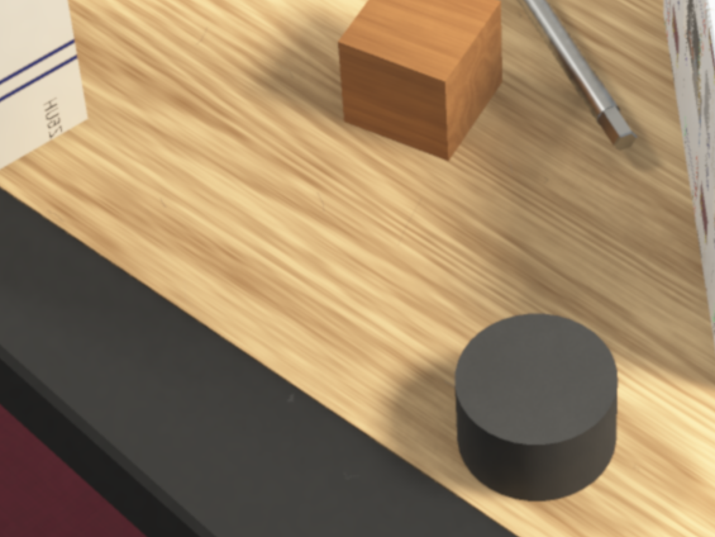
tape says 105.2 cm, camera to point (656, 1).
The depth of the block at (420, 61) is 98.9 cm.
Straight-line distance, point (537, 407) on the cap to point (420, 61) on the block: 13.1 cm.
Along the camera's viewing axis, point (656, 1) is 105.2 cm out.
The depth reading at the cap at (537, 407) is 91.5 cm.
